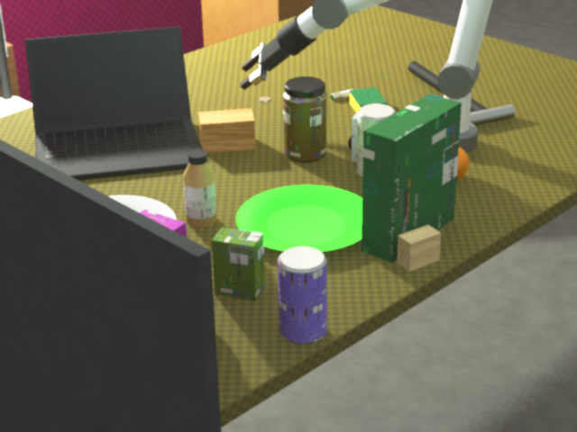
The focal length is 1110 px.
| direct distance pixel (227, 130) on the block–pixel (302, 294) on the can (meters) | 0.64 |
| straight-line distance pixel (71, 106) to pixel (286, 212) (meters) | 0.55 |
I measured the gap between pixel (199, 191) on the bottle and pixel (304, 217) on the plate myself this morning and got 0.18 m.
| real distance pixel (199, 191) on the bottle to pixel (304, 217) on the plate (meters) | 0.18 |
